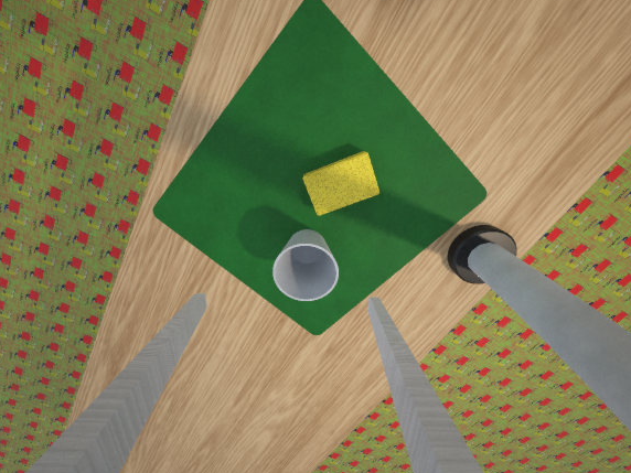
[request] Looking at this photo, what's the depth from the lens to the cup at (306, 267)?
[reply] 40.7 centimeters.
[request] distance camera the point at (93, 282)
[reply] 136 centimeters.
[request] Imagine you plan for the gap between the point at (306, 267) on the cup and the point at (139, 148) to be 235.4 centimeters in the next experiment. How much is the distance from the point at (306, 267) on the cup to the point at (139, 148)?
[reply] 110.2 centimeters.
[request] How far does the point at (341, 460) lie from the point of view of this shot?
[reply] 193.2 centimeters.
